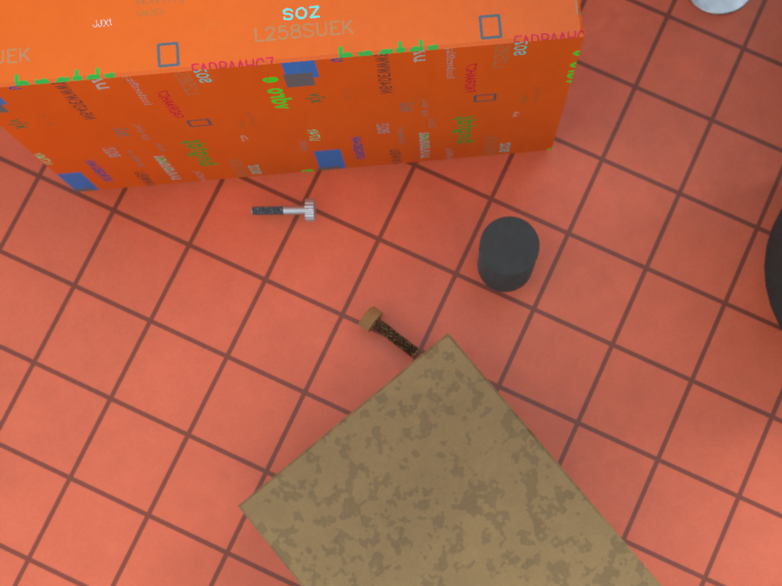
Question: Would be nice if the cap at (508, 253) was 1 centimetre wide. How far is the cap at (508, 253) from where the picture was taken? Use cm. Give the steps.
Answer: Real size ~ 1.7 cm
Edge pixels: (479, 250), (536, 258)
Size in pixels = sqrt((536 - 479)**2 + (258 - 250)**2) = 58 px
Focal length ~ 1160 px
Depth = focal length * real size / size in pixels = 1160 * 1.7 / 58 = 34.0 cm
